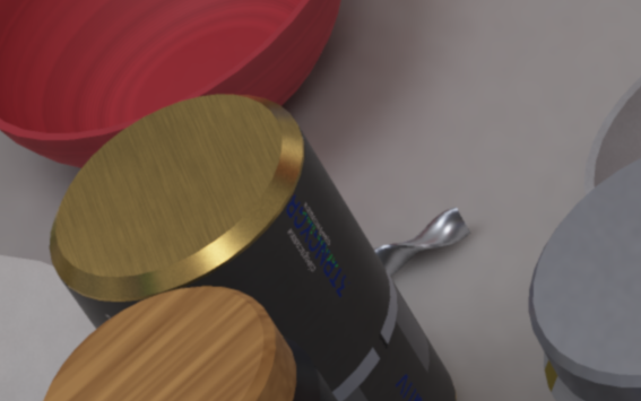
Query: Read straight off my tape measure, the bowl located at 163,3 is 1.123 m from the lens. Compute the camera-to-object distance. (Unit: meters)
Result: 1.123 metres
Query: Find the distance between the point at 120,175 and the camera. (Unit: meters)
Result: around 0.86 metres
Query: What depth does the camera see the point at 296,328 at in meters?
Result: around 0.838 metres
